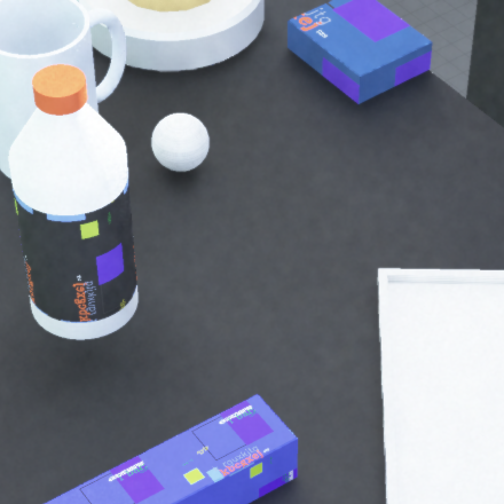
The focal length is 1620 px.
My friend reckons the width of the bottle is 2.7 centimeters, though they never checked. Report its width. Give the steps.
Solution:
Distance ≈ 95.9 cm
Edge pixels: (16, 206), (129, 196)
Apparent size = √((129 − 16)² + (206 − 196)²) = 113 px
Actual size = distance × apparent size ÷ focal length = 95.9 × 113 ÷ 1620 = 6.7 cm
